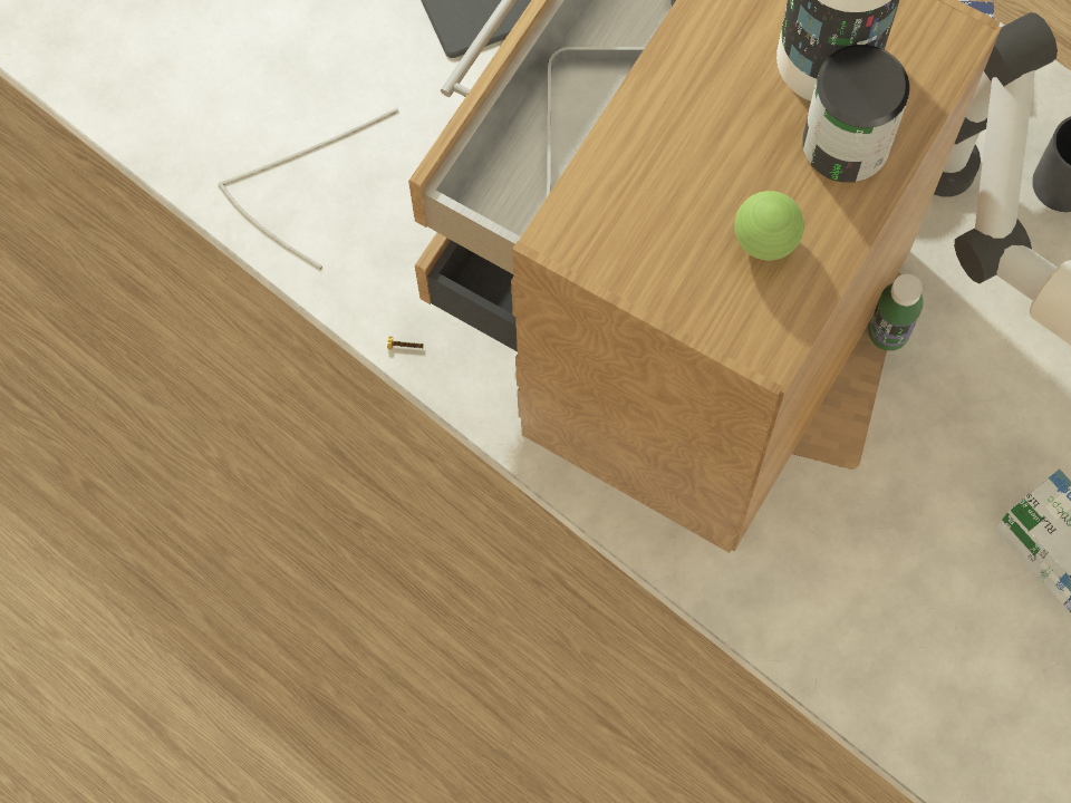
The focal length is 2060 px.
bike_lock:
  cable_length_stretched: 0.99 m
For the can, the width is 0.07 m.
